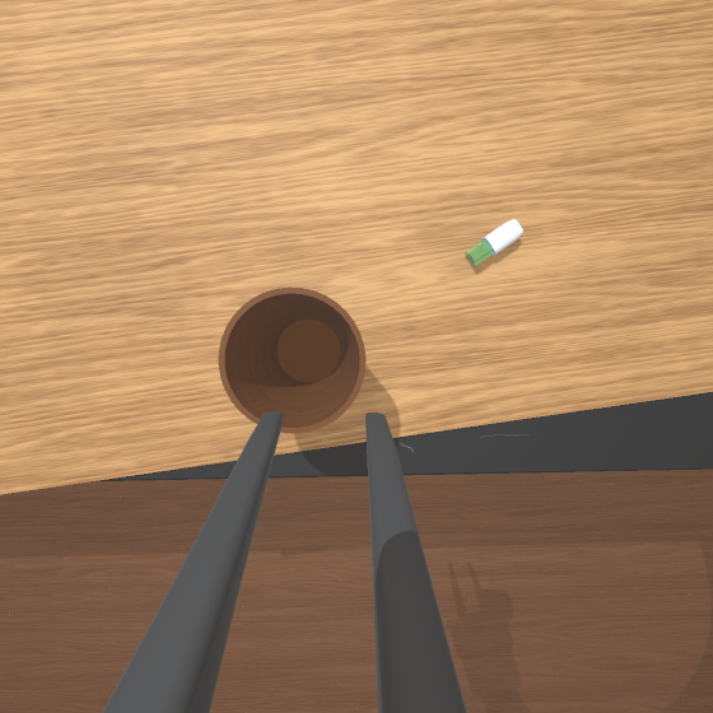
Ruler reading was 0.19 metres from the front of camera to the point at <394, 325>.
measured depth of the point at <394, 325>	0.19 metres
